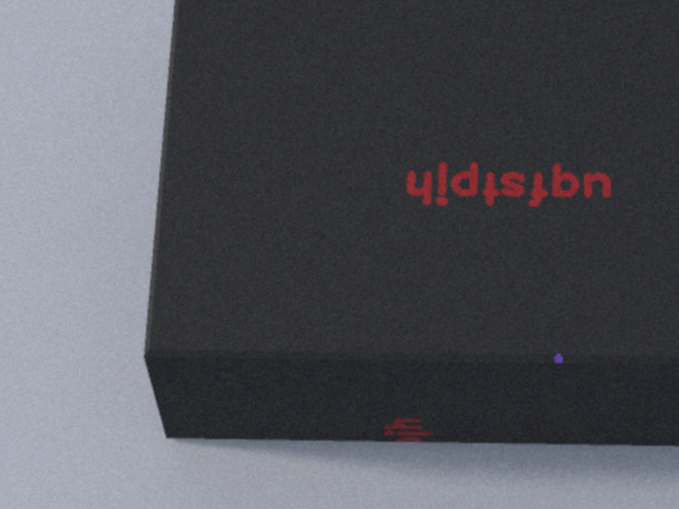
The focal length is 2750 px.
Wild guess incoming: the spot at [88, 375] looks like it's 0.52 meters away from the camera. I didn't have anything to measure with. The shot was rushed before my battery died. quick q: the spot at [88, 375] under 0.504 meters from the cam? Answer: yes
